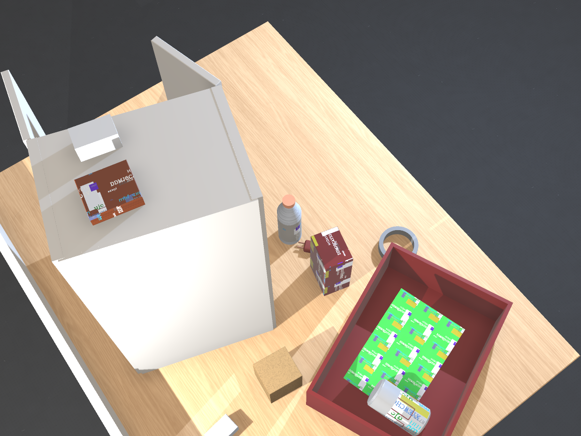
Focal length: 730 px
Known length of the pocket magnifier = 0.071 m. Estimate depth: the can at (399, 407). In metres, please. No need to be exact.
1.5 m
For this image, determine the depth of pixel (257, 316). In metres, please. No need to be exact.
1.6 m
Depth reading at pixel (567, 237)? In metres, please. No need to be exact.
2.7 m
